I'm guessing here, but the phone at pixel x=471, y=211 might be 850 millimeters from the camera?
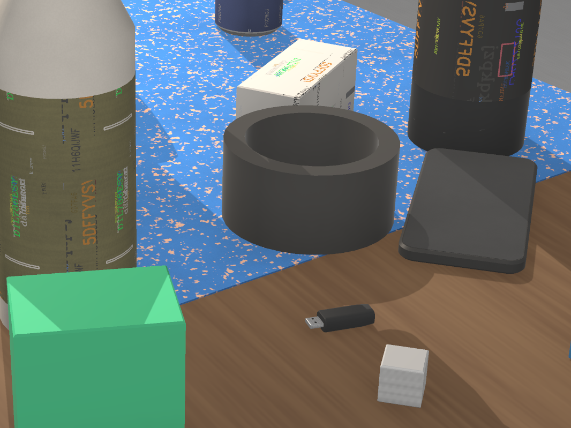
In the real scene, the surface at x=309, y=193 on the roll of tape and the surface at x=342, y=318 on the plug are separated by 86 millimeters, point to point.
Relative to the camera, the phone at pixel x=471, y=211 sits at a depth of 809 millimeters.
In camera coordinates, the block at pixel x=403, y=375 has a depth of 640 millimeters.
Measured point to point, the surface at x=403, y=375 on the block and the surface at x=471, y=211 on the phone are 194 millimeters apart.
